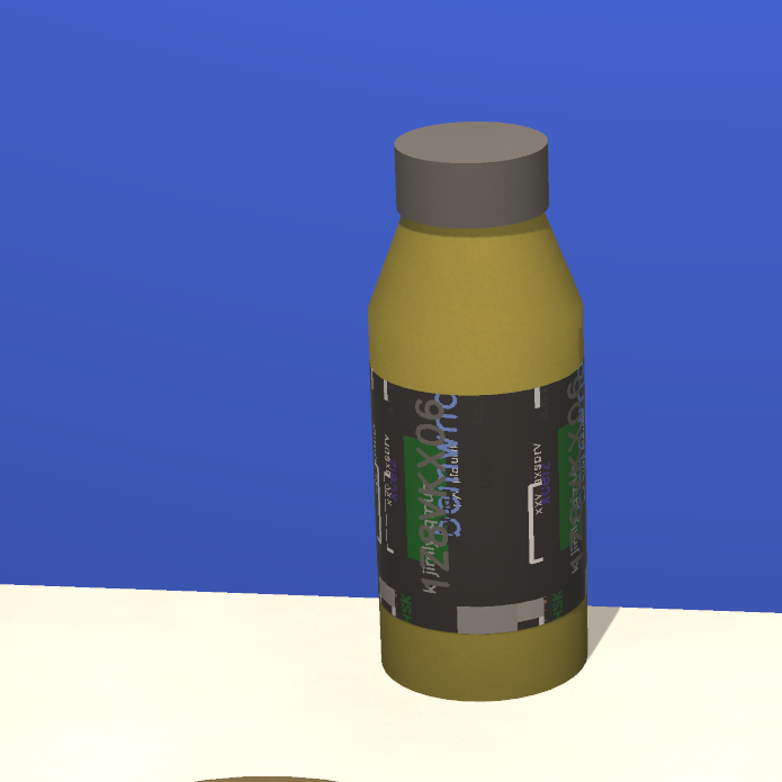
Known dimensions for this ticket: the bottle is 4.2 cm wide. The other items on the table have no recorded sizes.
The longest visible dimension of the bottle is 11.6 cm.
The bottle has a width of 4.2 cm.
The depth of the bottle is 57.4 cm.
